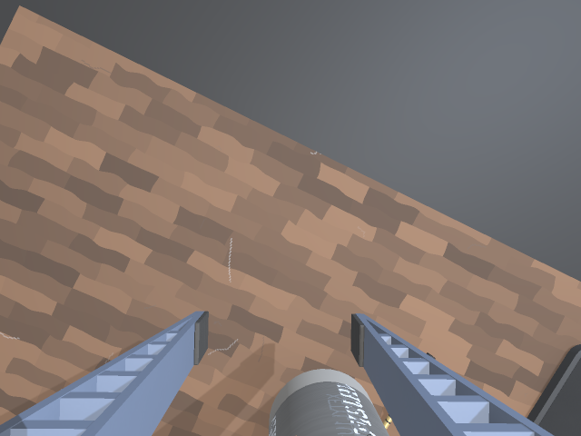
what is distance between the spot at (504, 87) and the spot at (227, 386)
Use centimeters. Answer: 25.9
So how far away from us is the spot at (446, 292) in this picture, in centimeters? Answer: 20.1
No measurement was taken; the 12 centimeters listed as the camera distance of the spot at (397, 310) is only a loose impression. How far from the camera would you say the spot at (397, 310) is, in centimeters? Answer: 19.9
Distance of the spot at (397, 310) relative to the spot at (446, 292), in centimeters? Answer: 3.4
